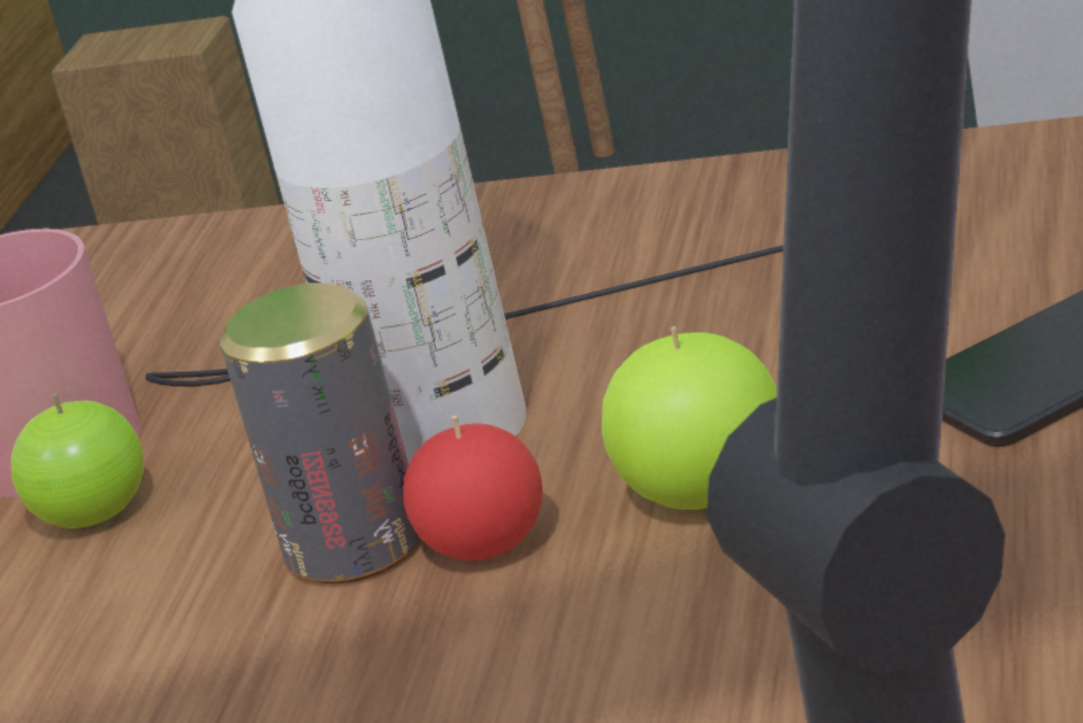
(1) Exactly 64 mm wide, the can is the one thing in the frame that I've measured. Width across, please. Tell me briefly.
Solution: For the can, the width is 64 mm.
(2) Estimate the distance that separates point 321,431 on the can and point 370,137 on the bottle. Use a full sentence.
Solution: The vector from point 321,431 on the can to point 370,137 on the bottle has a length of 133 mm.
